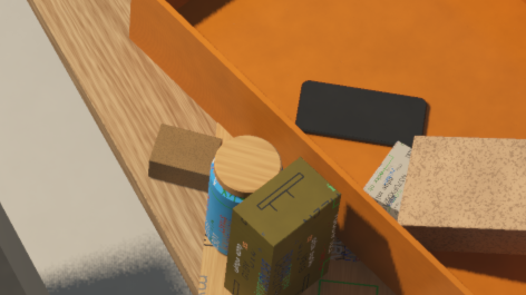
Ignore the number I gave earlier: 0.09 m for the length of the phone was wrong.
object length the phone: 0.14 m
